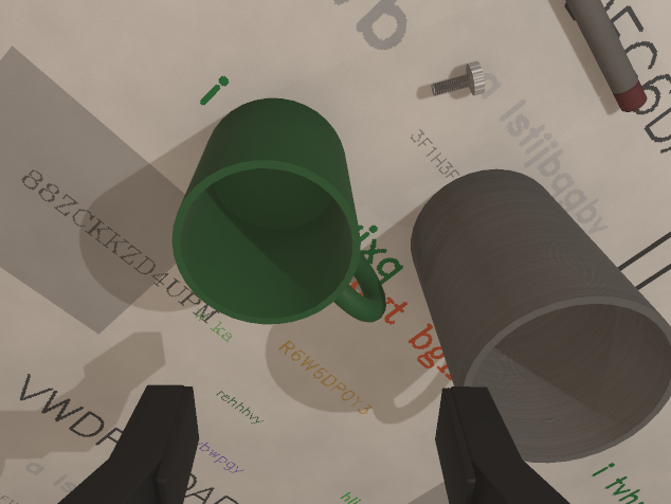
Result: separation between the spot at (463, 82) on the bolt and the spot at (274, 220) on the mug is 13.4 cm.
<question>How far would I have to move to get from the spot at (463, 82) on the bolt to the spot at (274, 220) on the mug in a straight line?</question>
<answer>Straight line: 13.4 cm.</answer>
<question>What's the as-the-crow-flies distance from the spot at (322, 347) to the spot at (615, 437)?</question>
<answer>19.7 cm</answer>
